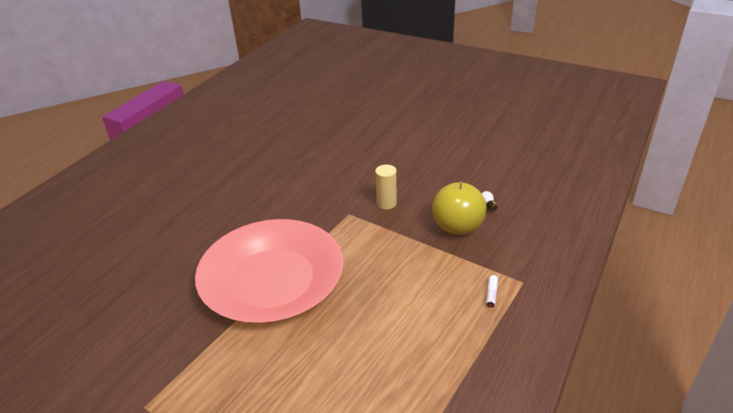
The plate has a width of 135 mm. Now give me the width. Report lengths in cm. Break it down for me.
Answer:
True size = 13.5 cm (your figure)
Answer: 13.5 cm
